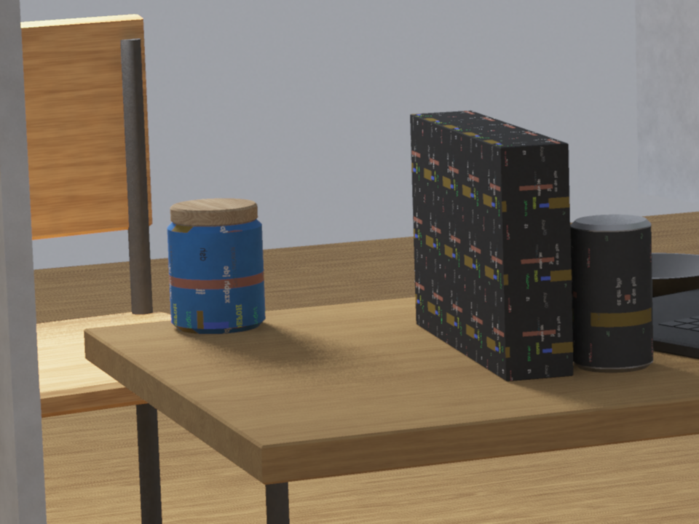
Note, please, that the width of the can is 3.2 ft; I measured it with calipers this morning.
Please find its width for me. Roughly 0.2 ft. The 3.2 ft figure must have the wrong number or unit.
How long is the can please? 0.4 ft
